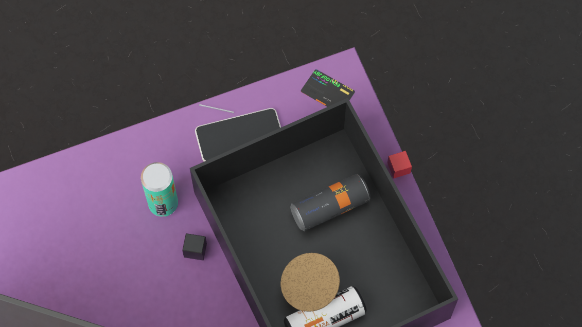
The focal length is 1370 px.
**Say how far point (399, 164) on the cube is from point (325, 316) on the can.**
31 cm

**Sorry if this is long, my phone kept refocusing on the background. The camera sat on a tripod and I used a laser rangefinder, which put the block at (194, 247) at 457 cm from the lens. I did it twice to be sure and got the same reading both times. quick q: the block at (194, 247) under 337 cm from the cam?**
no

